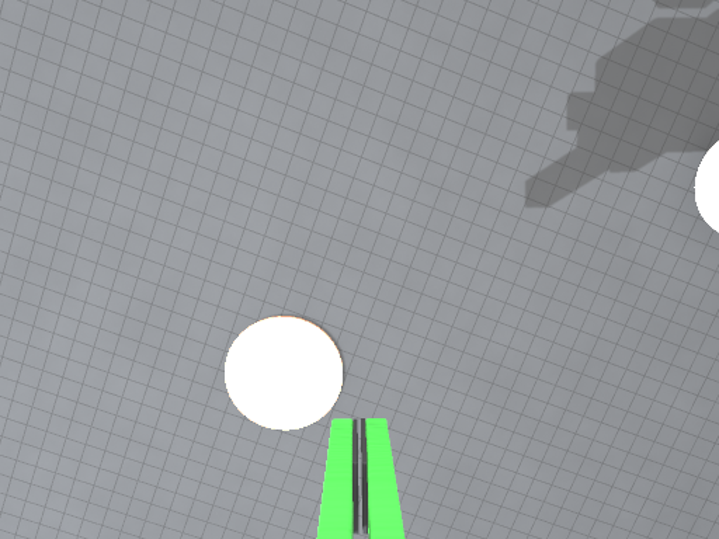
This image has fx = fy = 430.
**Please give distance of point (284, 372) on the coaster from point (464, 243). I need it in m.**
My estimate is 0.186 meters.

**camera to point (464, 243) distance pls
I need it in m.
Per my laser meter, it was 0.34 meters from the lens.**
Depth: 0.34 meters.

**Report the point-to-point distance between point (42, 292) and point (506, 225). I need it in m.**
0.368 meters

